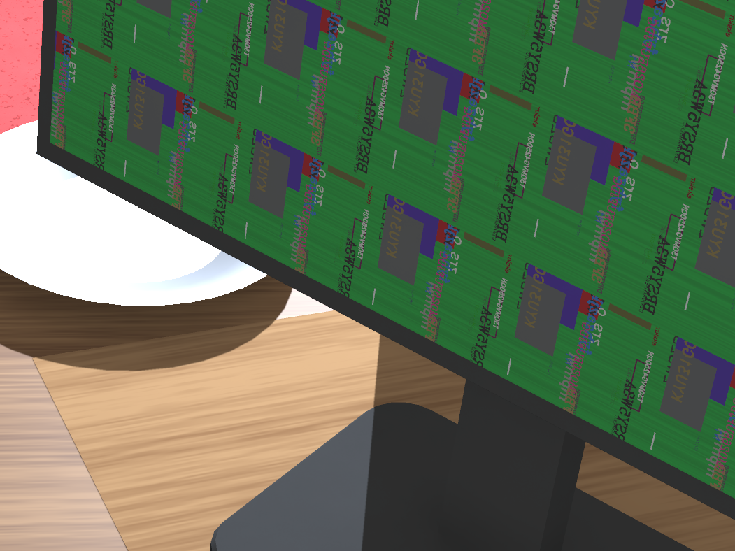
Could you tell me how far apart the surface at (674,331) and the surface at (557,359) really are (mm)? About 66 mm.
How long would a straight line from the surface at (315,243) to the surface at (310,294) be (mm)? About 29 mm.
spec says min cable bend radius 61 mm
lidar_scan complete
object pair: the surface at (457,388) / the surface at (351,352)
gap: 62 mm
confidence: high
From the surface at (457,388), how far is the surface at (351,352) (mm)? 62 mm.
